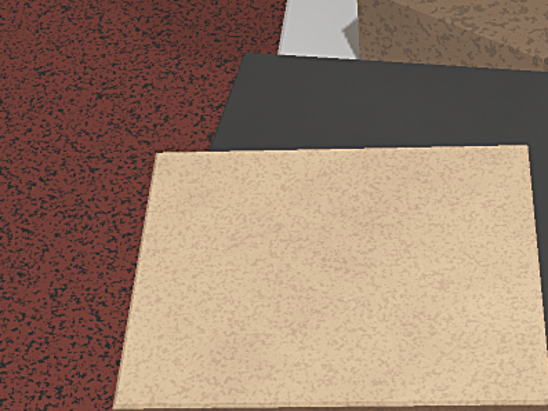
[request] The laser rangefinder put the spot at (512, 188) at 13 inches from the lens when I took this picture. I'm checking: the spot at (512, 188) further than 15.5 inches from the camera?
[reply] no
